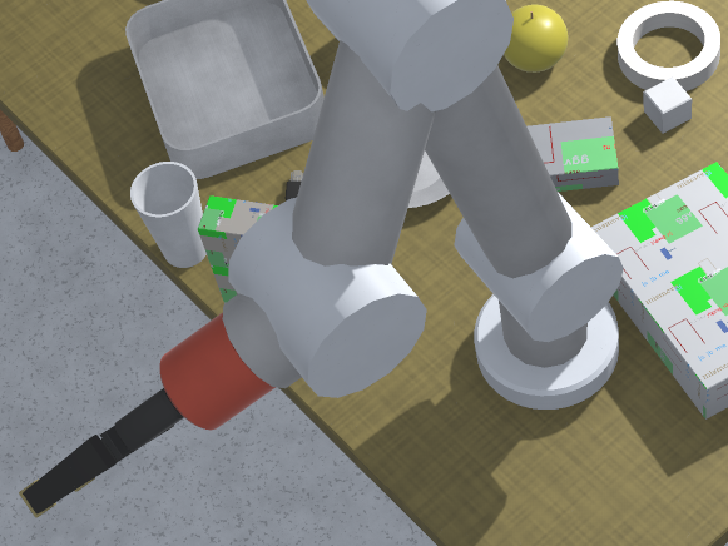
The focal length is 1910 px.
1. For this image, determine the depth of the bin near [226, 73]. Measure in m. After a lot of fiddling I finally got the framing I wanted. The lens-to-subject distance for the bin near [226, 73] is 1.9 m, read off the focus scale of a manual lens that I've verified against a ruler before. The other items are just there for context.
1.9
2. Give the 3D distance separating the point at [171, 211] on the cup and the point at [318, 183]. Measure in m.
0.6
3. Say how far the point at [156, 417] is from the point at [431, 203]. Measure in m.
0.5
